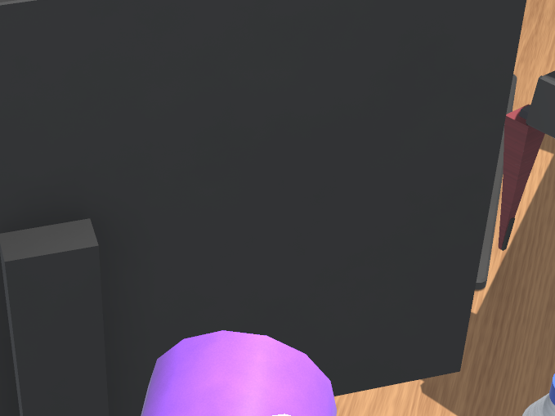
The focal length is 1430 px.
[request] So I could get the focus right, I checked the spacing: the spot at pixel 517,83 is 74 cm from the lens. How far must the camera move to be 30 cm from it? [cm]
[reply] 44 cm
